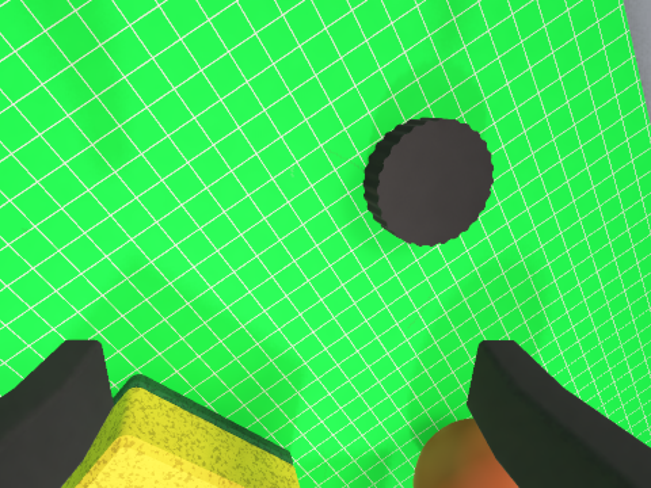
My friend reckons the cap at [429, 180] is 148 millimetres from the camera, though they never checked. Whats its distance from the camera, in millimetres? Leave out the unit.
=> 131
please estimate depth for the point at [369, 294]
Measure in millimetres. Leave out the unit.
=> 152
